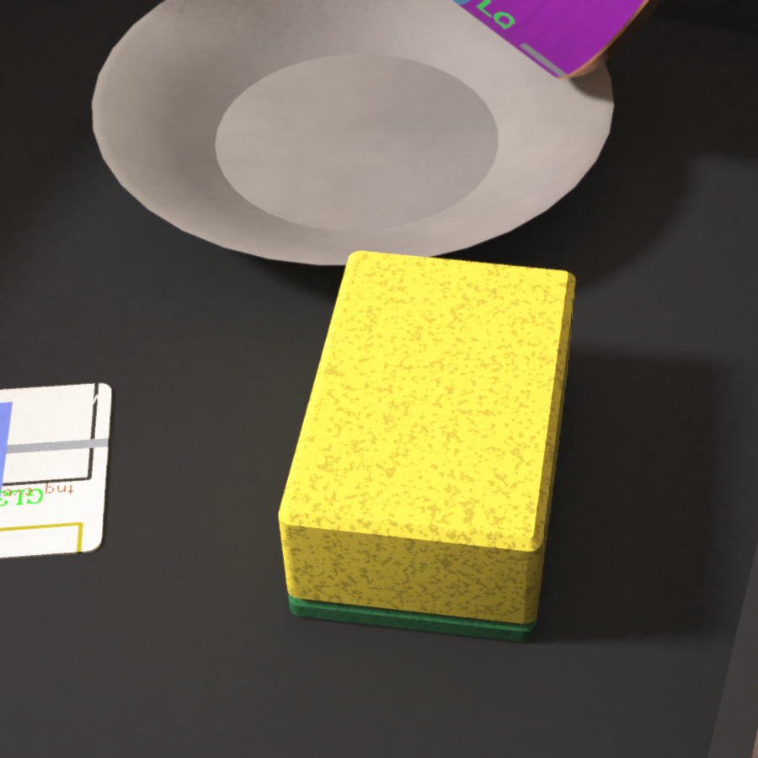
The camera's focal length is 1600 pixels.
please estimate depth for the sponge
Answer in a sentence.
The sponge is at a depth of 0.353 metres.
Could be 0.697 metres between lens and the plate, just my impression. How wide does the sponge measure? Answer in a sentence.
The physical width of the sponge comes out to 0.057 metres.
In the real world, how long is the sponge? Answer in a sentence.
The longest visible dimension of the sponge is 0.092 metres.
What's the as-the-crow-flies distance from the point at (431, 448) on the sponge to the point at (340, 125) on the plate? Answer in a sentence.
The vector from the point at (431, 448) on the sponge to the point at (340, 125) on the plate has a length of 0.162 metres.
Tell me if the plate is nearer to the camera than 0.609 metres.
Yes
